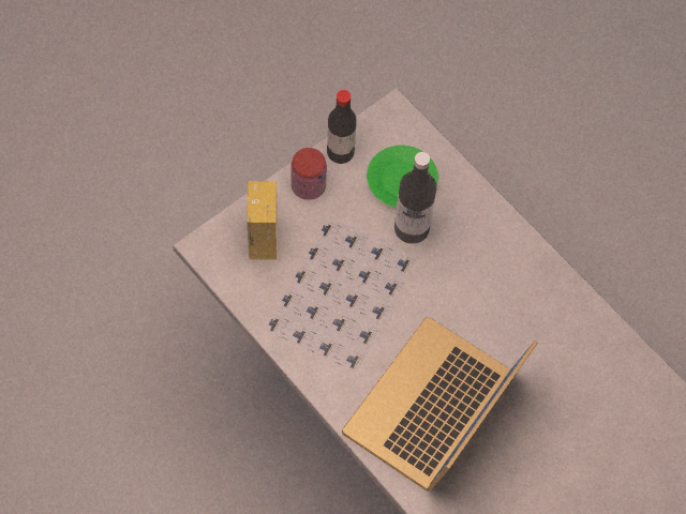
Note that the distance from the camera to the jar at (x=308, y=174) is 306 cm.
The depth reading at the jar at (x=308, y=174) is 306 cm.
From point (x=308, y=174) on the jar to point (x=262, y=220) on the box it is 17 cm.
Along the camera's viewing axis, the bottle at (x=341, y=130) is 307 cm out.
